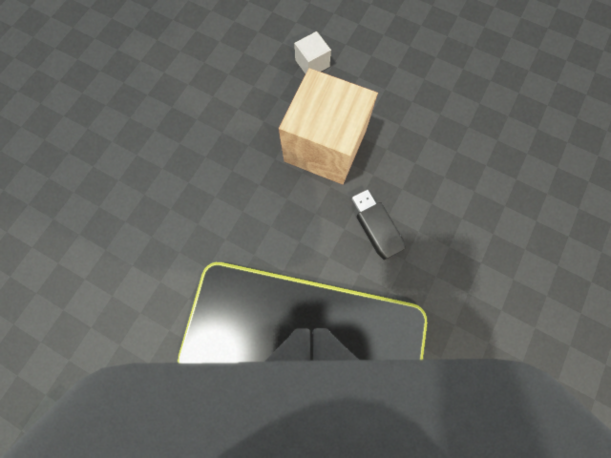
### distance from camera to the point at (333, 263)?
It's roughly 0.22 metres from the lens.

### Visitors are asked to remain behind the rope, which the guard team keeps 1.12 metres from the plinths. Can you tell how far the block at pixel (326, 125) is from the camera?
Maybe 0.2 metres.

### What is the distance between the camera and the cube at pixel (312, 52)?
About 0.24 metres from the camera.

